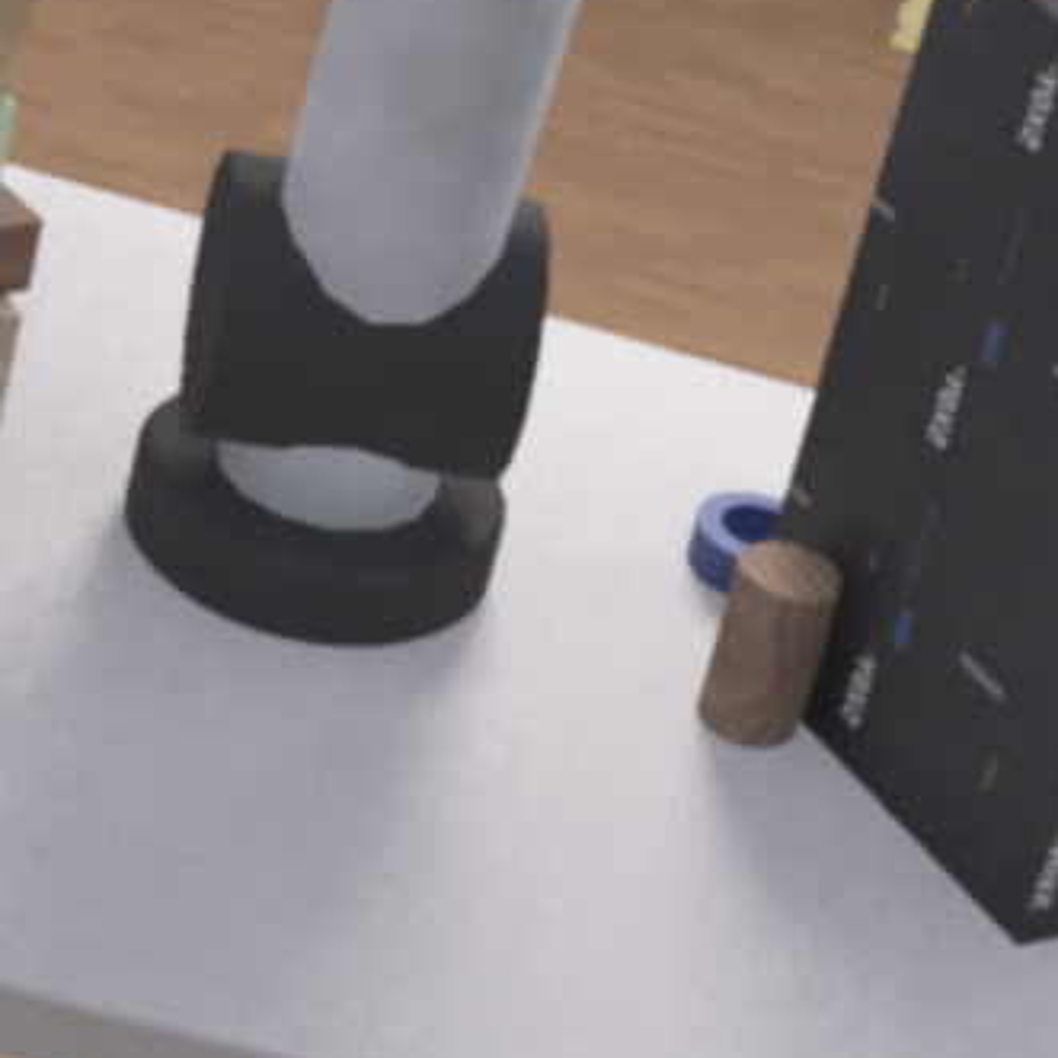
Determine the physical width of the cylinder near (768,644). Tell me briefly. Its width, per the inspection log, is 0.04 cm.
About 0.04m, going by the photo. Is 0.04 cm a typo?
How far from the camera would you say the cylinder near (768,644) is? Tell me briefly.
Close to 2.03m.
